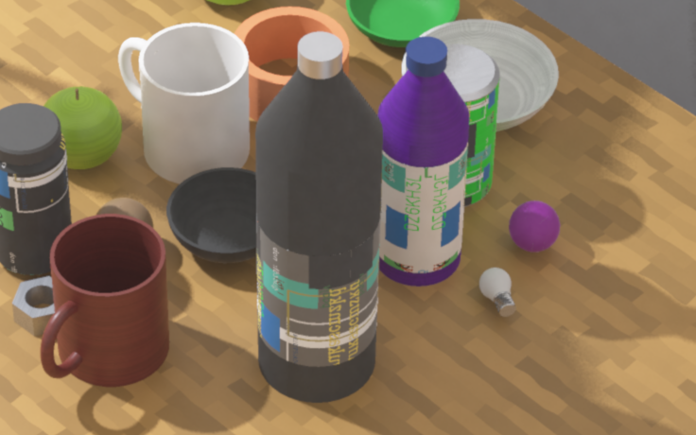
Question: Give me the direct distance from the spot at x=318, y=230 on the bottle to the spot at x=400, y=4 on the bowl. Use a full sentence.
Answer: The distance from the spot at x=318, y=230 on the bottle to the spot at x=400, y=4 on the bowl is 0.49 meters.

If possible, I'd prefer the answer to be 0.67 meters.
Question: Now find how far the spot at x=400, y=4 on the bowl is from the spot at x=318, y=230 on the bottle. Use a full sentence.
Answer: Between the spot at x=318, y=230 on the bottle and the spot at x=400, y=4 on the bowl, the distance is 0.49 meters.

